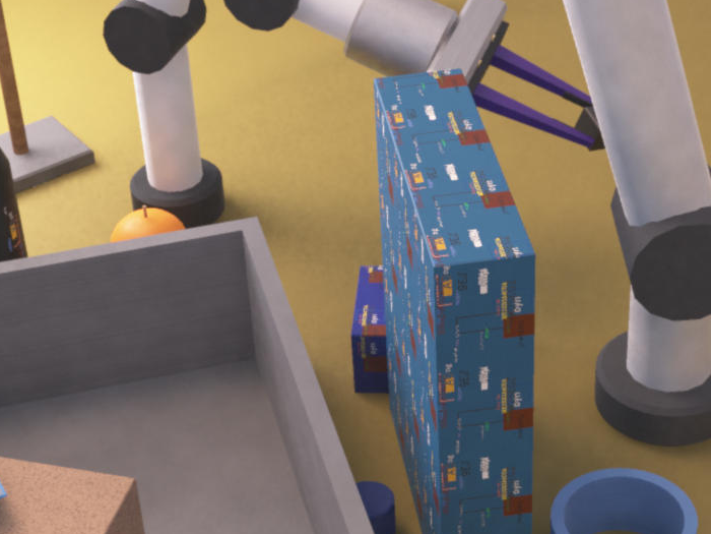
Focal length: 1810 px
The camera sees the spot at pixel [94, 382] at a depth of 1333 mm.
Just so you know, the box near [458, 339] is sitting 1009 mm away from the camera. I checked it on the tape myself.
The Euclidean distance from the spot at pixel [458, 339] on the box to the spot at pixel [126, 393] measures 397 mm.
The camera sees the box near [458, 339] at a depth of 1009 mm.
